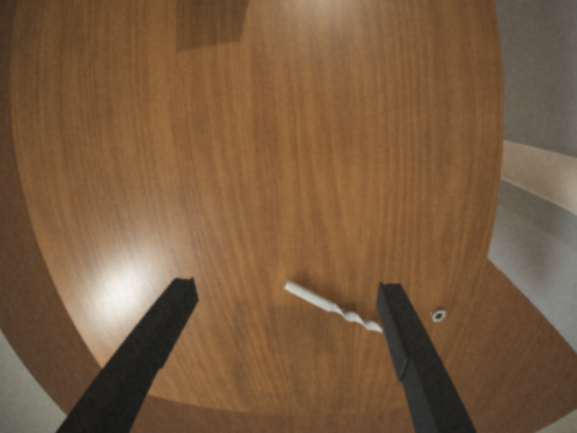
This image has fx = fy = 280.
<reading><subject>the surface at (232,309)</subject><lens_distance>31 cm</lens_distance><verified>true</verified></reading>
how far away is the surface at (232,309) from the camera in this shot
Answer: 31 cm
